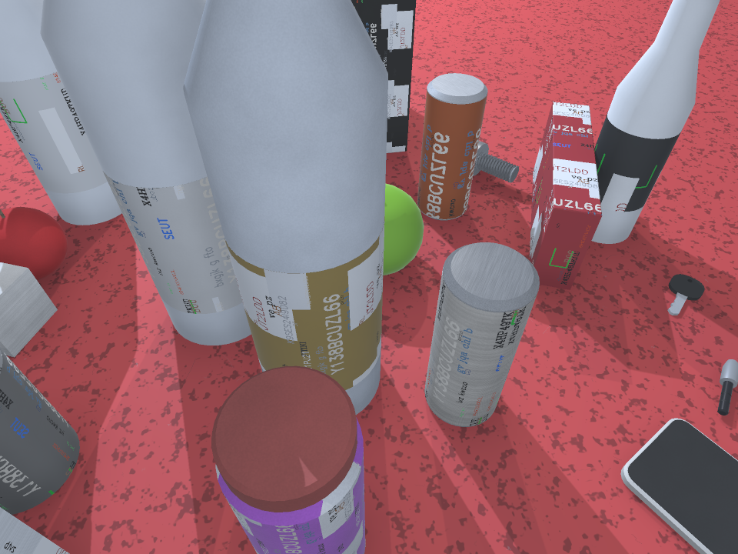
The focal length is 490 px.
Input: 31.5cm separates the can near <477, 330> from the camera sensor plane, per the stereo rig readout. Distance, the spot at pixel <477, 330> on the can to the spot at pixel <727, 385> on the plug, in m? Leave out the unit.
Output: 0.272
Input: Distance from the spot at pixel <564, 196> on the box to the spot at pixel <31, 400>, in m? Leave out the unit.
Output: 0.461
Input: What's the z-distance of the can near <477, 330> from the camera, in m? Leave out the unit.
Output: 0.315
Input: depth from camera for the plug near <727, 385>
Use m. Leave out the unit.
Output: 0.426
